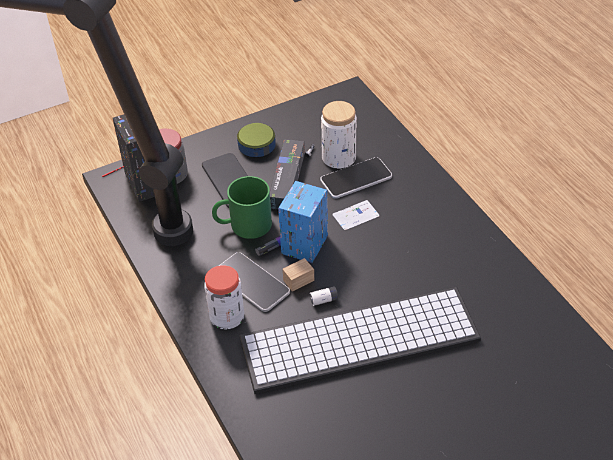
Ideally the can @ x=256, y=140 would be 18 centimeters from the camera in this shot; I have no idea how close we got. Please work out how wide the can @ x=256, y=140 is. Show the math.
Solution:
Depth ≈ 212.4 cm
Opposite edges: (237, 140), (275, 140)
Size in pixels = 275 - 237 = 38 px
Focal length ≈ 960 px
True size = depth · size in pixels / focal length = 212.4 · 38 / 960 = 8.4 cm
